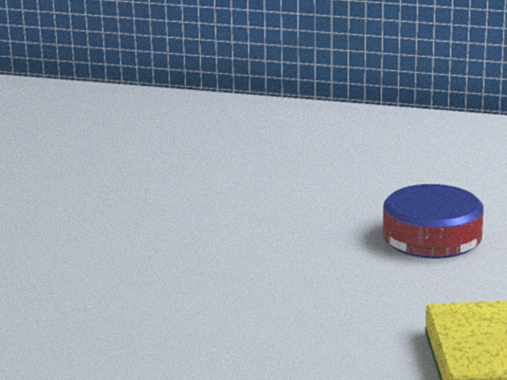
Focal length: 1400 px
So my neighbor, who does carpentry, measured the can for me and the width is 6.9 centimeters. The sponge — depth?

About 81 centimeters.

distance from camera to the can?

About 95.8 centimeters.

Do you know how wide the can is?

6.9 centimeters.

